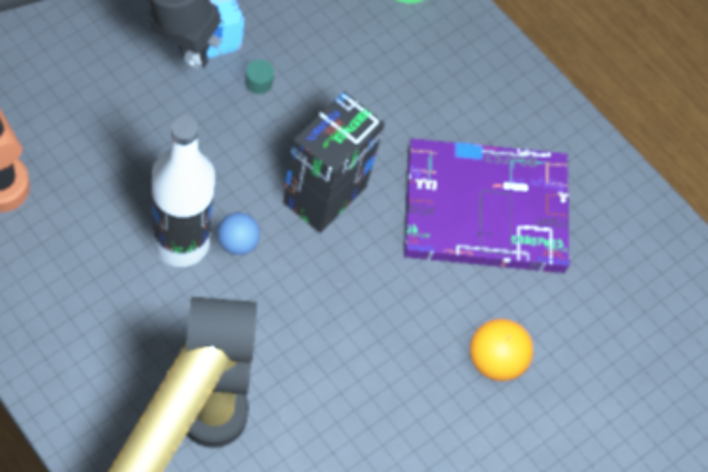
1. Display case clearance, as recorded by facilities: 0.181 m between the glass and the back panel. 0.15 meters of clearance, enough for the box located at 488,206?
no
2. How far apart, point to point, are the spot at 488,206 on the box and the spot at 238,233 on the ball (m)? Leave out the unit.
0.34
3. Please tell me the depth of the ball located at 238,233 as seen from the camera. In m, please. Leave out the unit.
1.84
